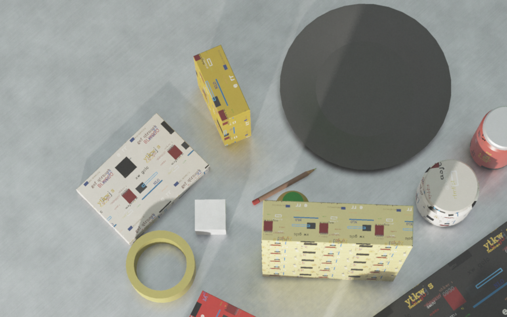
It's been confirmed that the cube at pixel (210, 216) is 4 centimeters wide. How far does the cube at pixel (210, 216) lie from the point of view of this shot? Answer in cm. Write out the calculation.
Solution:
True span = 4.0 cm (as stated)
Edge pixels: (195, 217), (225, 217)
Apparent span = 225 - 195 = 30 px
Focal length: about 1620 px
Depth = focal length * true span / apparent span = 1620 * 4.0 / 30 = 216.0 cm
